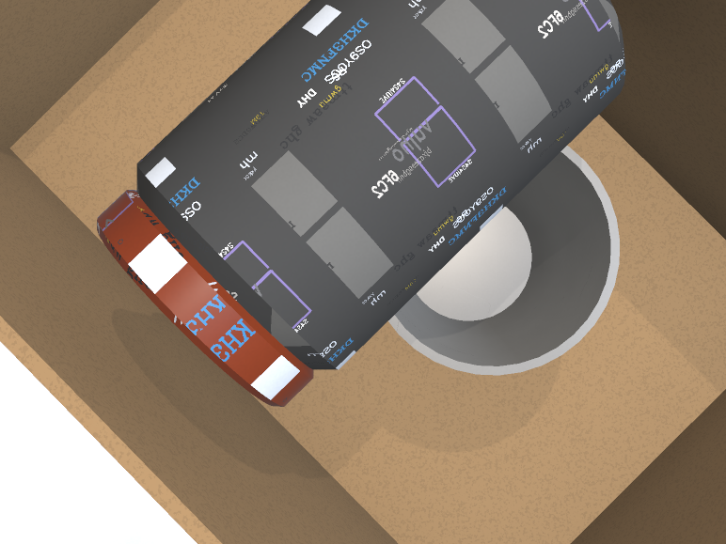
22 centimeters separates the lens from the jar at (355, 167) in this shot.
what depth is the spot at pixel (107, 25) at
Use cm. 37 centimeters
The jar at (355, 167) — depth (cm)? 22 centimeters
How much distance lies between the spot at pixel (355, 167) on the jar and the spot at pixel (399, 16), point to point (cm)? 4 centimeters
